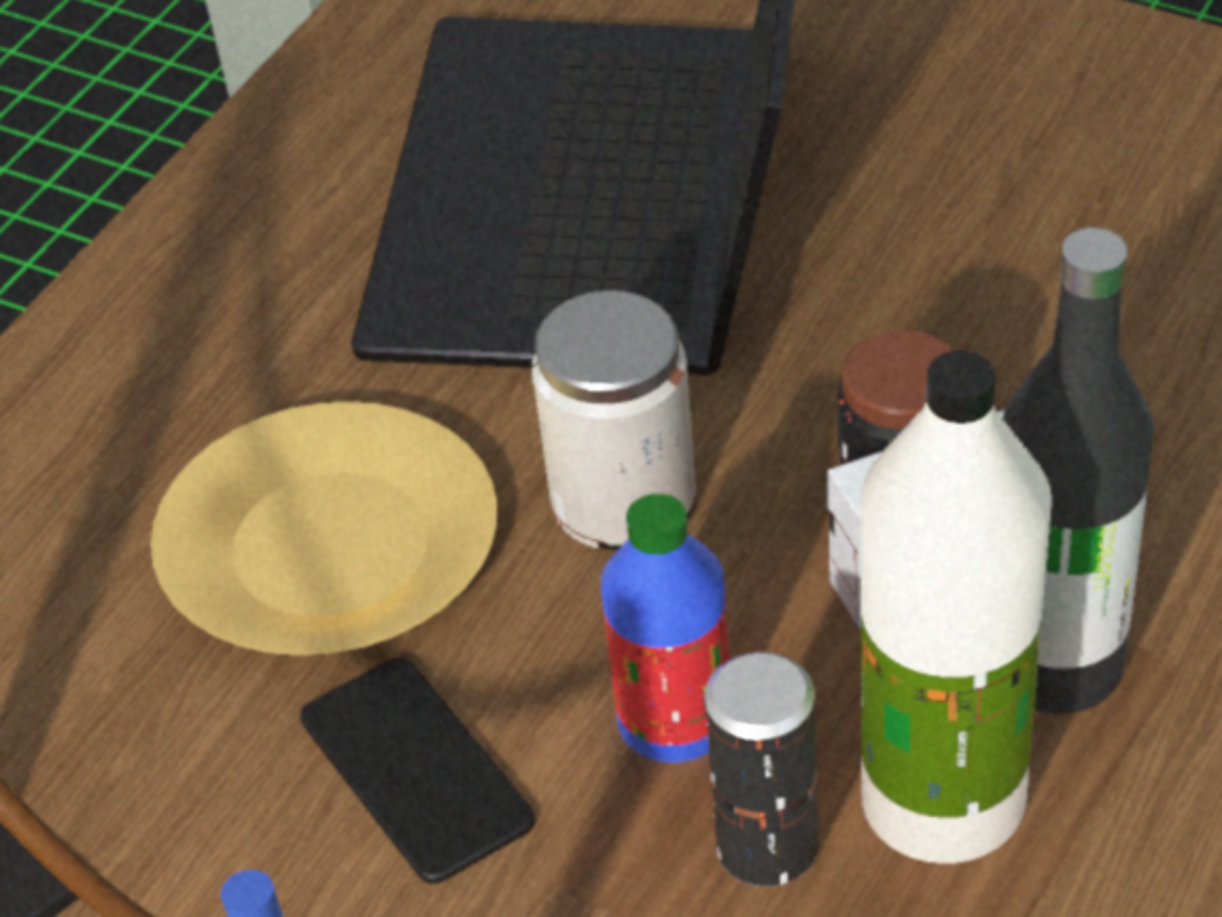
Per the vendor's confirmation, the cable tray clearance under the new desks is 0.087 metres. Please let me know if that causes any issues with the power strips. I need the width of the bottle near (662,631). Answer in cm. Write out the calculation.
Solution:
Distance from the camera ≈ 128.0 cm
Edges: (607, 633), (726, 621)
Apparent size = √((726 - 607)² + (633 - 621)²) = 120 px
Focal length ≈ 2520 px
True size = distance from the camera · apparent size / focal length = 128.0 · 120 / 2520 = 6.1 cm
